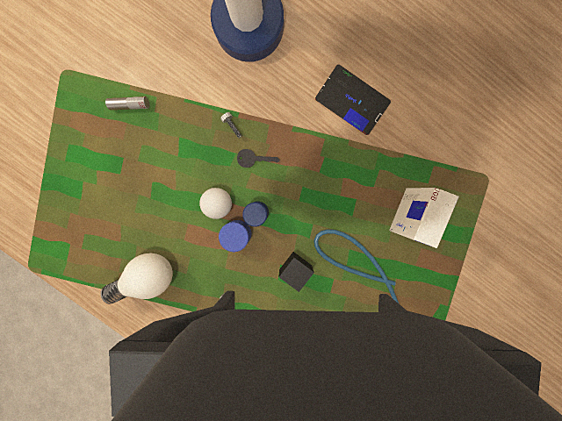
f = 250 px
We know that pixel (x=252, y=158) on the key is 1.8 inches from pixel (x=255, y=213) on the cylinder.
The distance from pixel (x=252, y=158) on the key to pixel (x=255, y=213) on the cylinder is 1.8 inches.
